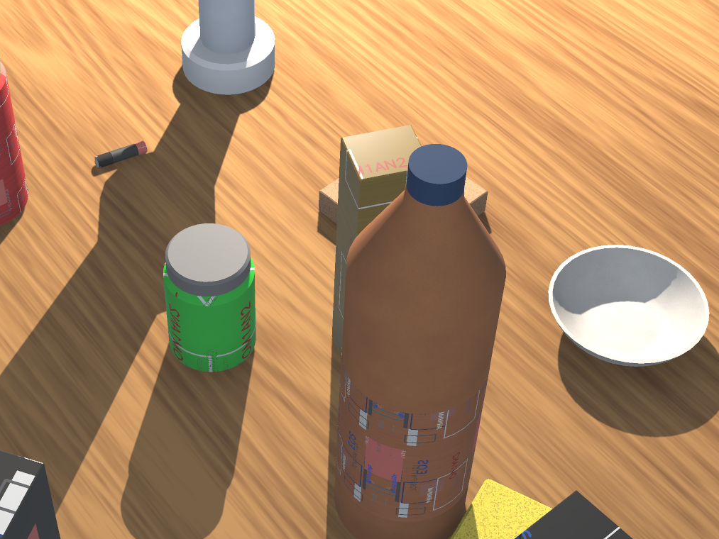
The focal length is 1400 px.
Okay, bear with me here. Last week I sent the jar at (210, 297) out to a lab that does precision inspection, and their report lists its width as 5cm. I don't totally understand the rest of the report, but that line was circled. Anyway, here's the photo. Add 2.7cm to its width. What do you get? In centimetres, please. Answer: 7.7cm
